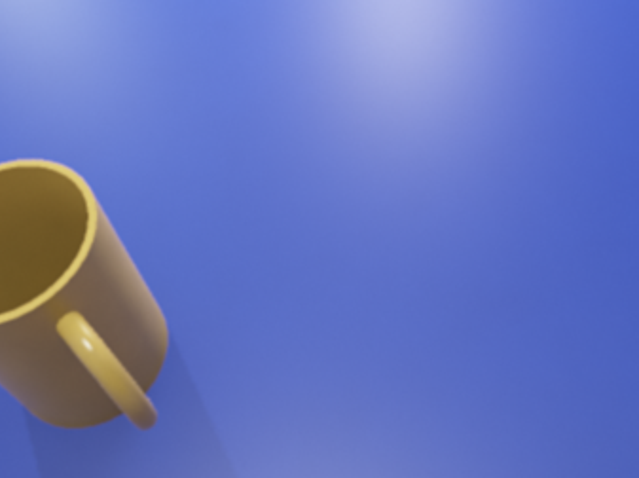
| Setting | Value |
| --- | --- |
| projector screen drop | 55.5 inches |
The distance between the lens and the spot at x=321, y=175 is 16.4 inches.
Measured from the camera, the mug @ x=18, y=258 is 13.8 inches away.
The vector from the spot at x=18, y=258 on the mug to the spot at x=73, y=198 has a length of 2.1 inches.
